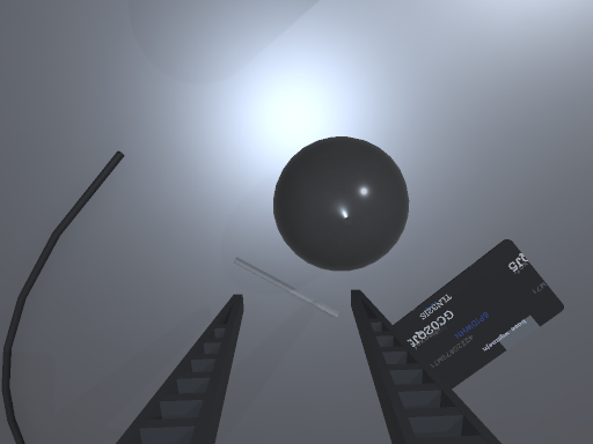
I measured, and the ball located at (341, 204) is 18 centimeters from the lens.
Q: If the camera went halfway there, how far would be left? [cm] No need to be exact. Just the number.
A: 9
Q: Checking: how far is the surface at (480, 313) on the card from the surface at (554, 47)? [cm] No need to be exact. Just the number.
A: 18
